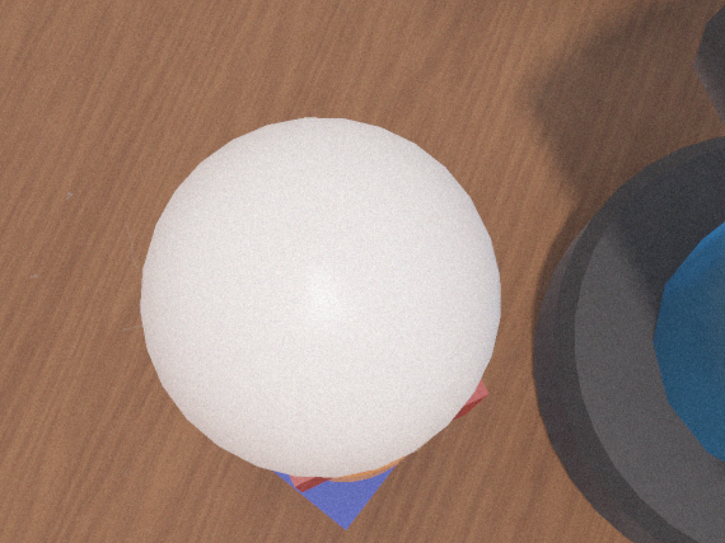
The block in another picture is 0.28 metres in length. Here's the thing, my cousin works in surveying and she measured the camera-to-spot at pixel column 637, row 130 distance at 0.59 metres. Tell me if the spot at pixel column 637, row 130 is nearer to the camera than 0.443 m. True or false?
false
